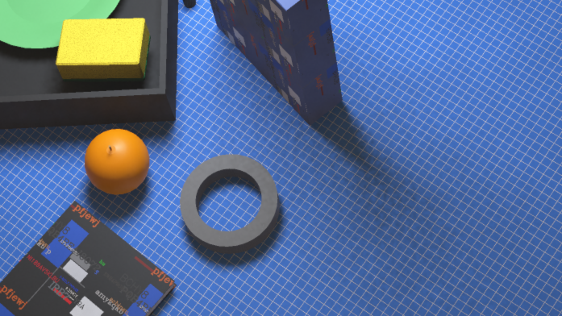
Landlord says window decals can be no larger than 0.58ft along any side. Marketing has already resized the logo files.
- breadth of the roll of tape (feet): 0.4
